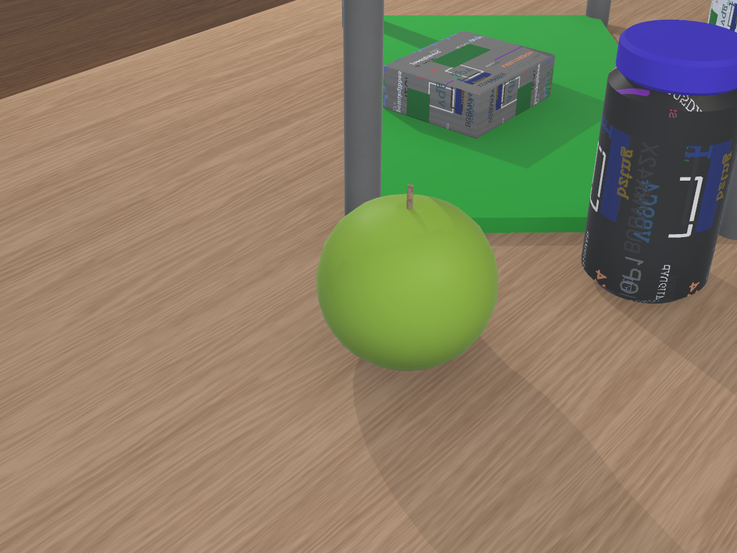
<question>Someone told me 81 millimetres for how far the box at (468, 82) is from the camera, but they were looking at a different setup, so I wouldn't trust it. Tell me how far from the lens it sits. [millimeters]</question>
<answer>591</answer>
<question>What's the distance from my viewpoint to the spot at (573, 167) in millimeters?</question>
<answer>563</answer>
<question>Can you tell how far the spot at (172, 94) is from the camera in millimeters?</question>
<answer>672</answer>
